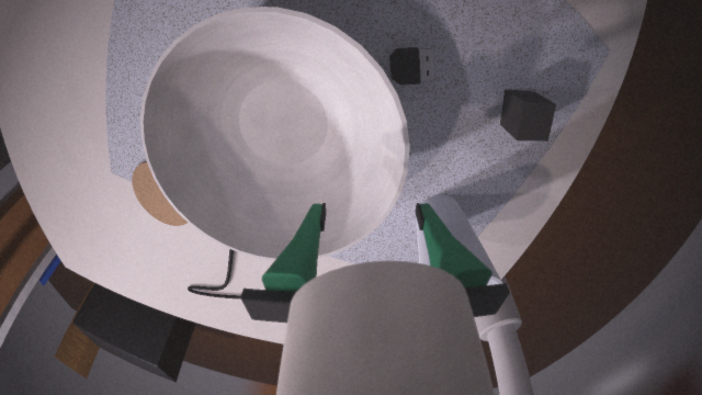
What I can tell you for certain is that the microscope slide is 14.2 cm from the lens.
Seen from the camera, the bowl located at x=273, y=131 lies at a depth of 23.2 cm.
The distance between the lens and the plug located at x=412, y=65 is 19.1 cm.
